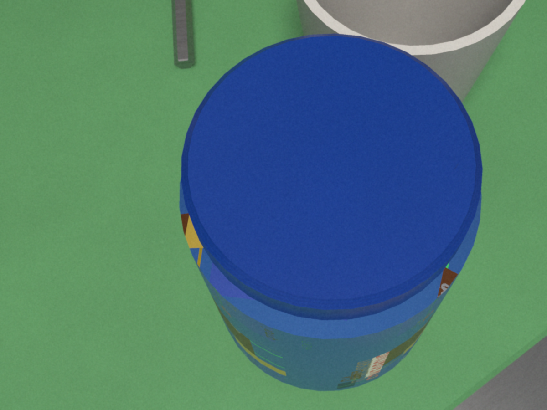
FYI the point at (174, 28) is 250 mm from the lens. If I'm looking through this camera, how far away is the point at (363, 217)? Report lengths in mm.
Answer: 137
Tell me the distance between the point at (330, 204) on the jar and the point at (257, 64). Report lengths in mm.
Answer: 31
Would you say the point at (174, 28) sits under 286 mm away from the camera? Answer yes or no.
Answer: Yes
